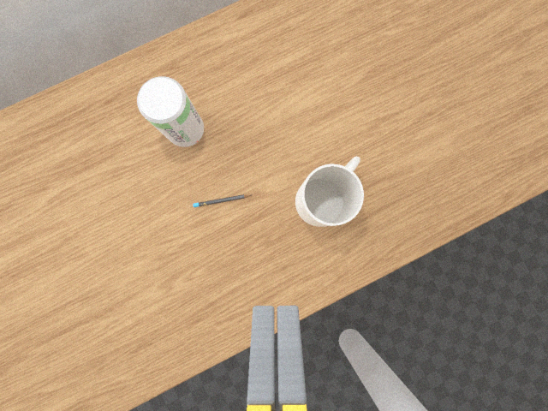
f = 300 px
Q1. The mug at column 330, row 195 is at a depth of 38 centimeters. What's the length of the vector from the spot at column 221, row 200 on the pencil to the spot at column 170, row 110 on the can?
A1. About 12.3 centimeters.

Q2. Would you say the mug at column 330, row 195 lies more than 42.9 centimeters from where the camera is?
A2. Nope.

